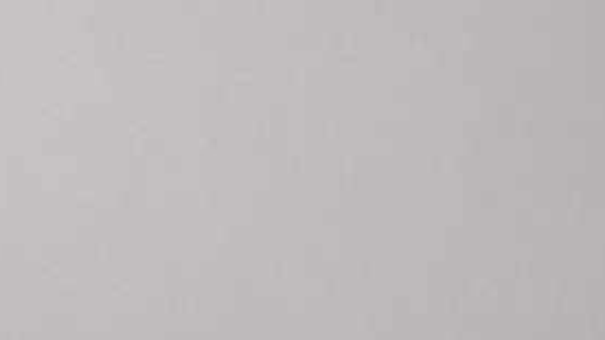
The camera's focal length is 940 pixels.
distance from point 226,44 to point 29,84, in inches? 1.9 inches.
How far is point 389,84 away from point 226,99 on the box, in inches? 1.5 inches.
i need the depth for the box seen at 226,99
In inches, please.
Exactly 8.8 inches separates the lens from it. 8.8 inches.
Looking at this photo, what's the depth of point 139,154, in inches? 8.9 inches.
